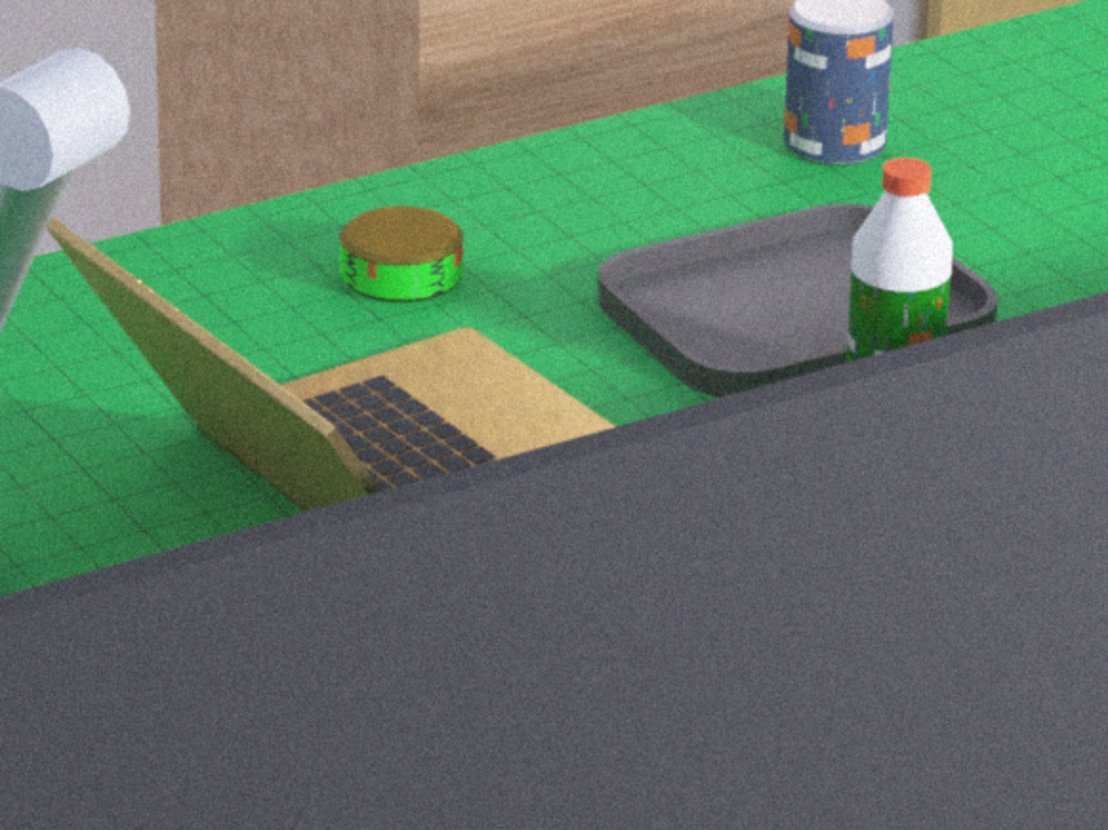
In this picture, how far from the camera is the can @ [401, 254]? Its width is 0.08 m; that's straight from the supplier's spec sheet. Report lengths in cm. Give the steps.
True size ≈ 8.0 cm (as stated)
Edge pixels: (340, 254), (462, 254)
Size in pixels = 462 − 340 = 122 px
Focal length ≈ 4640 px
Distance from the camera = focal length × true size ÷ size in pixels = 4640 × 8.0 ÷ 122 = 304.3 cm
